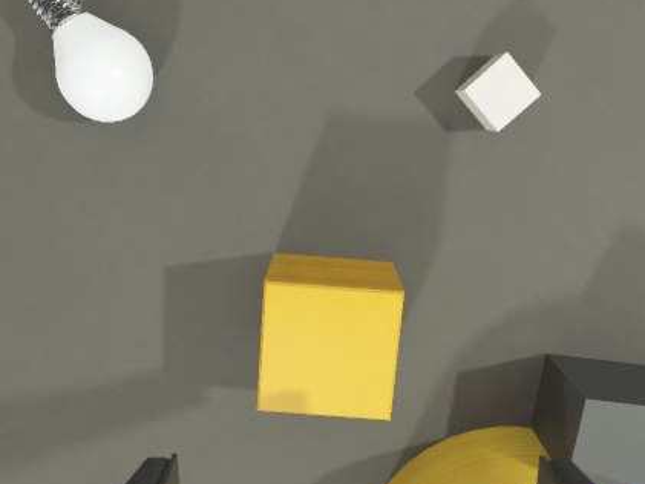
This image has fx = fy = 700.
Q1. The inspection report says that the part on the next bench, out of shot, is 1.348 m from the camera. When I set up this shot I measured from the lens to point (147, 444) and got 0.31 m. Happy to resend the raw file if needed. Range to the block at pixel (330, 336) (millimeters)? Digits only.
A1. 247

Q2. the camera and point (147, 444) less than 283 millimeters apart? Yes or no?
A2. no

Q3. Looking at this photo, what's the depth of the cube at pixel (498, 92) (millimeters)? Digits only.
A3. 260

